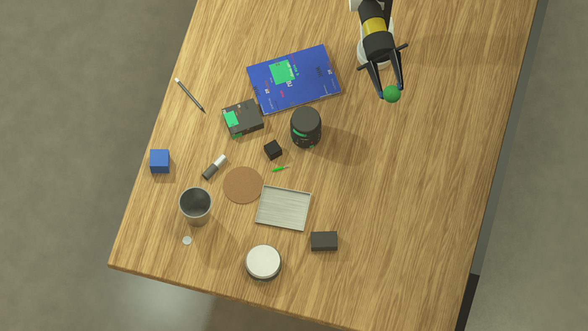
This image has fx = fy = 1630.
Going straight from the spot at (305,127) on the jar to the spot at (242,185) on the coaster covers 0.21 m.
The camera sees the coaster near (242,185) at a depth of 3.86 m.
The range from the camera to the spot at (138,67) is 4.67 m.
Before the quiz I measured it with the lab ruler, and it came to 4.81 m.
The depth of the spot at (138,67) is 4.81 m.
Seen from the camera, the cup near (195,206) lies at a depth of 3.95 m.
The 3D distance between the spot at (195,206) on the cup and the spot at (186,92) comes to 0.31 m.
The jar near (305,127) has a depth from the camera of 3.93 m.
